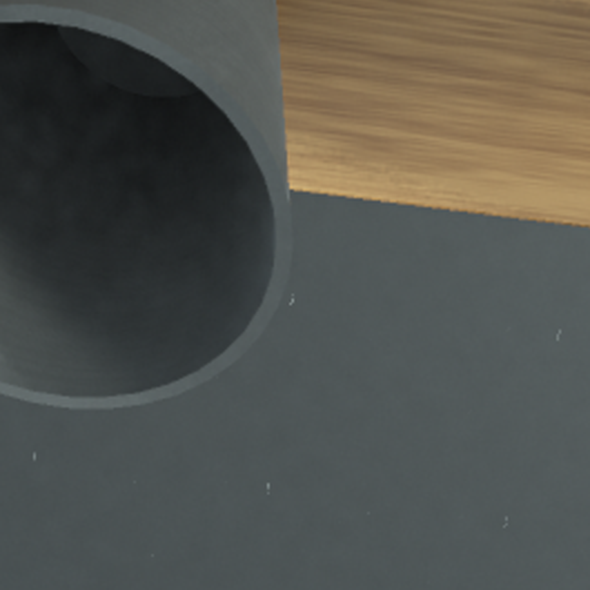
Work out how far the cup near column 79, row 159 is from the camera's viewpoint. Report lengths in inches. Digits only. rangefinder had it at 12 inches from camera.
12
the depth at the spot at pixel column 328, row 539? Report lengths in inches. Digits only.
54.9
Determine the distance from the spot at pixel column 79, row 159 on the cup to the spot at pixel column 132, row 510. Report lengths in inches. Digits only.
44.5
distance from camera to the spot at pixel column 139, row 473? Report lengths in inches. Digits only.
53.4
